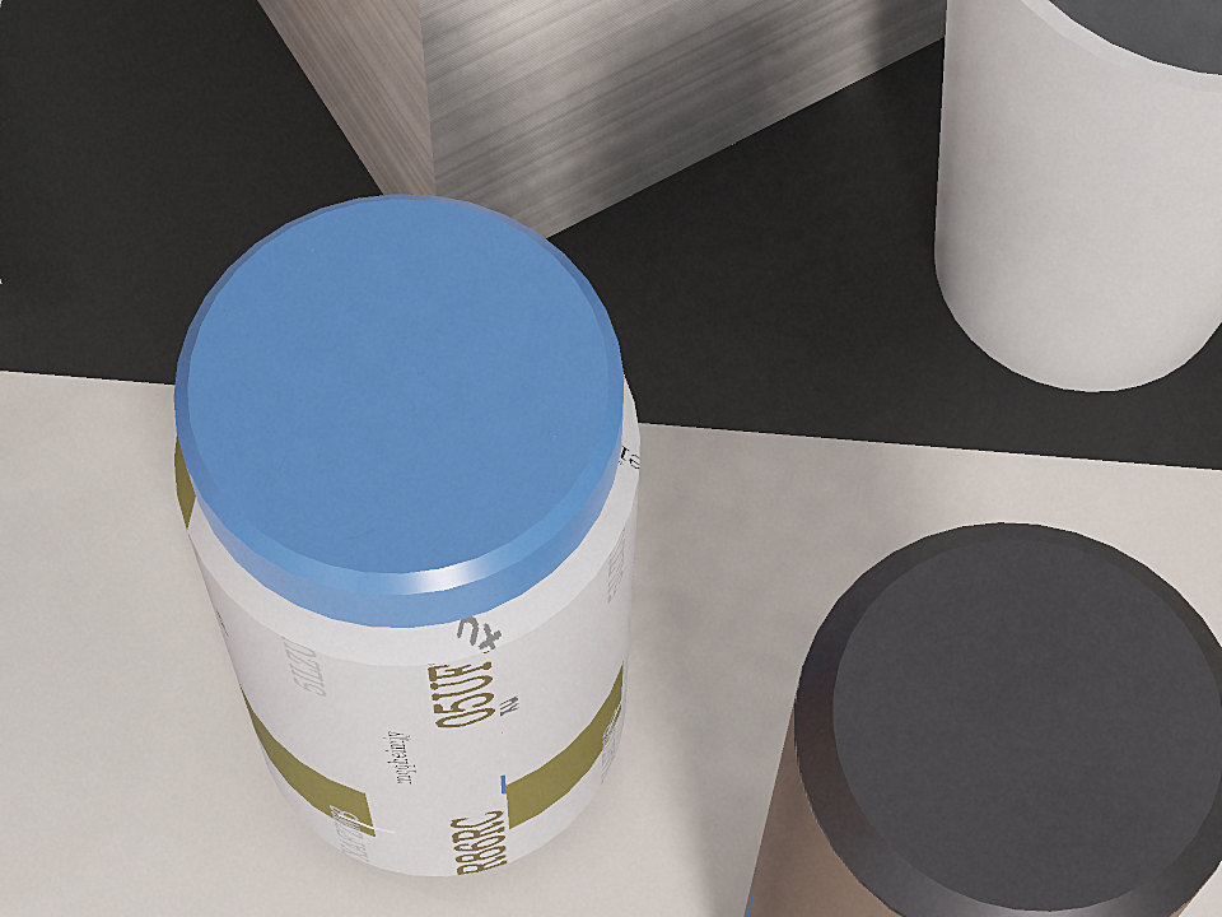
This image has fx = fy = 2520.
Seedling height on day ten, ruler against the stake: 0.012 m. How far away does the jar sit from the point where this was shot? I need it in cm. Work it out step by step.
Actual size ~ 5.9 cm
Endpoints: (190, 539), (635, 531)
Size in pixels = sqrt((635 - 190)**2 + (539 - 531)**2) = 445 px
Distance = focal length * actual size / size in pixels = 2520 * 5.9 / 445 = 33.4 cm
